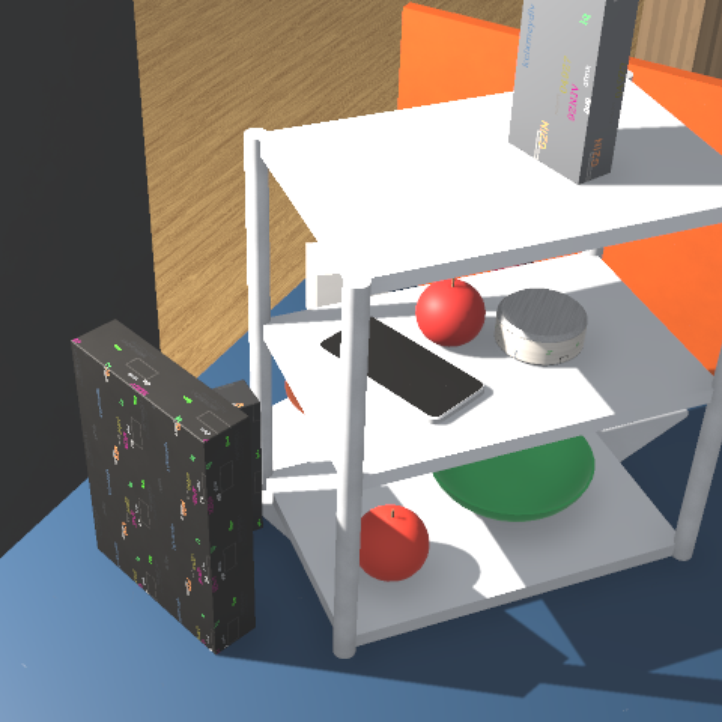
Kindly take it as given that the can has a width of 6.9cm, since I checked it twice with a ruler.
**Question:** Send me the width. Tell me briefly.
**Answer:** It's 6.9cm, as stated.

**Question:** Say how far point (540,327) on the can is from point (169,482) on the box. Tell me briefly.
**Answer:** It comes to 30.7cm.

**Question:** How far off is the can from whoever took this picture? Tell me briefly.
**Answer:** The camera is 102.6cm from the can.

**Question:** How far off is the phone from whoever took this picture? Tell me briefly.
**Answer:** Depth: 101.4cm.

